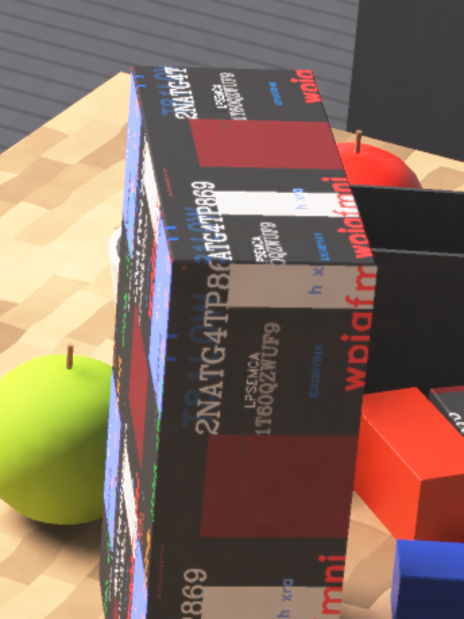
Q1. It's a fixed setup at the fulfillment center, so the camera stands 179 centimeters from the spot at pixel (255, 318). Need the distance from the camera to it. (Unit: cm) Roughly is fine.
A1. 179 centimeters

